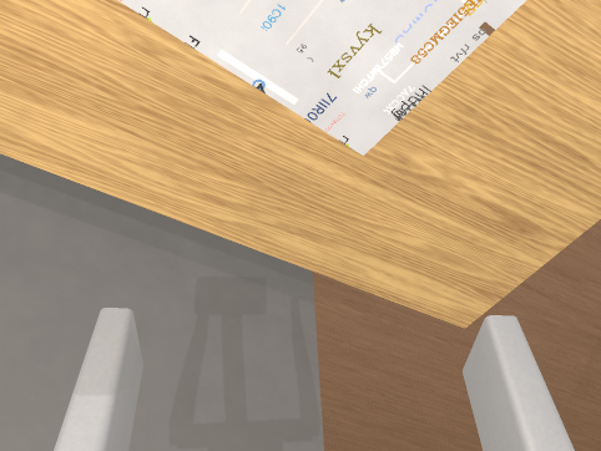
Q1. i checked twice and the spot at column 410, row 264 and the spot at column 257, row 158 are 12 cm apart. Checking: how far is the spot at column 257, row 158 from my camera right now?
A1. 32 cm.

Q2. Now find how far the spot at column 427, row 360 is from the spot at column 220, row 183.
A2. 121 cm.

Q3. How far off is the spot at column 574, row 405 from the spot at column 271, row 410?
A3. 130 cm.

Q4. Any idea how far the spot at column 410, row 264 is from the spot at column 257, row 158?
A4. 12 cm.

